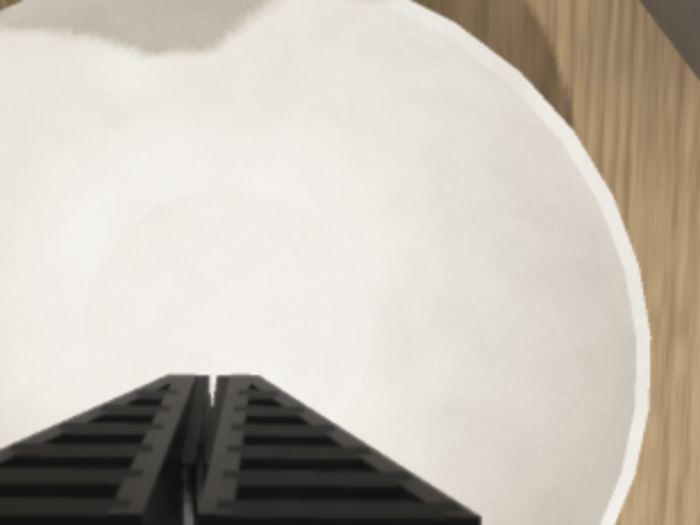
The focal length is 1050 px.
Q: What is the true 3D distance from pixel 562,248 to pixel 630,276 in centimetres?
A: 2.1cm
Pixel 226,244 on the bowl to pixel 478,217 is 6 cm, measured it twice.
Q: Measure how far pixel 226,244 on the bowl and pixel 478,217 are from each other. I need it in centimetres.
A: 6cm
